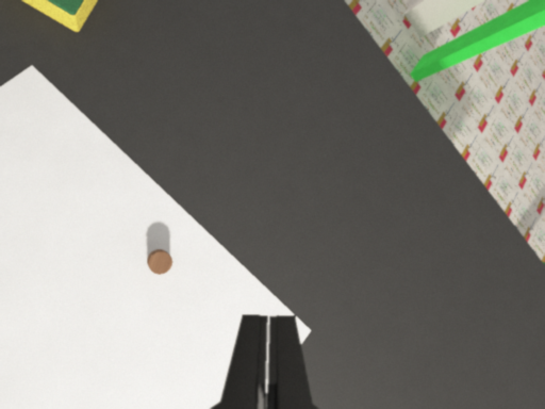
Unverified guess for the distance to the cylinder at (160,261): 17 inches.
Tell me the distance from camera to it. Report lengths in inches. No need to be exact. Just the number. 15
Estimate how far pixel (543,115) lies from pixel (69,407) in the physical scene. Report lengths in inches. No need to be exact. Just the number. 104
